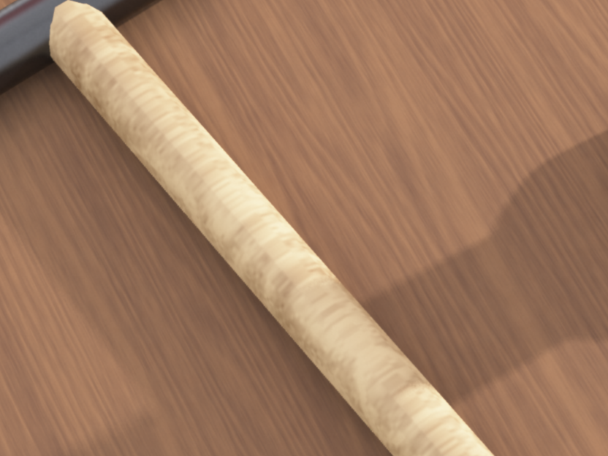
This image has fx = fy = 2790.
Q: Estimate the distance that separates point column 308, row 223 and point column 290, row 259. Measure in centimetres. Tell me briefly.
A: Close to 4.1 cm.
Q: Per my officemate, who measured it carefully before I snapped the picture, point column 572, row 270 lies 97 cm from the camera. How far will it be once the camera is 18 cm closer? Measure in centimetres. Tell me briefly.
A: That would be 79 cm.
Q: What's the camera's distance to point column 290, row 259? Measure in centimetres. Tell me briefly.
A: Depth: 95.4 cm.
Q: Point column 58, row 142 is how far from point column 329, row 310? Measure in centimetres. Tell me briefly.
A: It comes to 14.3 cm.
